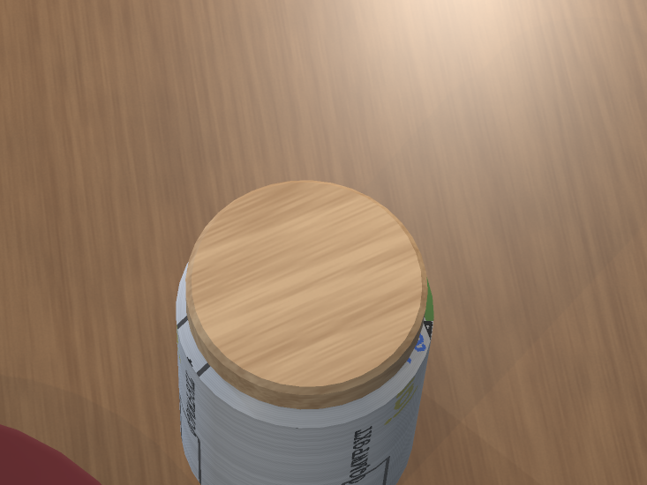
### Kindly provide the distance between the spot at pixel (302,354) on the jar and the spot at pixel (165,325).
5.7 inches

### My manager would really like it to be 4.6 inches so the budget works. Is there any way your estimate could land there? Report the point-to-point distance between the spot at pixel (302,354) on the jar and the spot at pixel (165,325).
5.7 inches

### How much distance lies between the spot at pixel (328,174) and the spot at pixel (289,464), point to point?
6.6 inches

